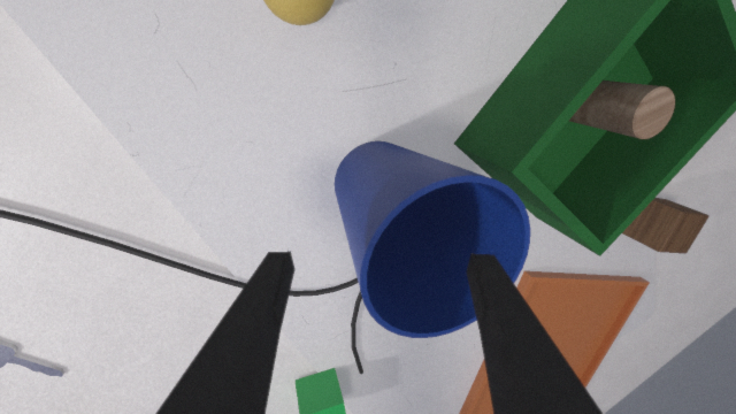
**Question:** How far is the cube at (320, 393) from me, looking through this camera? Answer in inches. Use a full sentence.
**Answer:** Along the camera's viewing axis, the cube at (320, 393) is 12 in out.

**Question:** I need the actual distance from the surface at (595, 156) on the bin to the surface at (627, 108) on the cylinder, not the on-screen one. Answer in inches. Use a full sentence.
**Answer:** A straight line from the surface at (595, 156) on the bin to the surface at (627, 108) on the cylinder would be 4.3 in long.

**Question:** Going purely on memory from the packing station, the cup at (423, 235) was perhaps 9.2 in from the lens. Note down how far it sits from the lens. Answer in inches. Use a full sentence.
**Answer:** The range from the camera to the cup at (423, 235) is 9.4 in.

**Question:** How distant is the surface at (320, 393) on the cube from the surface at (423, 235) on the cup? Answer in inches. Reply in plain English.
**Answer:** Straight-line distance, the surface at (423, 235) on the cup to the surface at (320, 393) on the cube: 6.9 in.

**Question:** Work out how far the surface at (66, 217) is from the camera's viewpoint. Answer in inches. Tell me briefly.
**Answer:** The surface at (66, 217) sits 8.4 in from the camera.

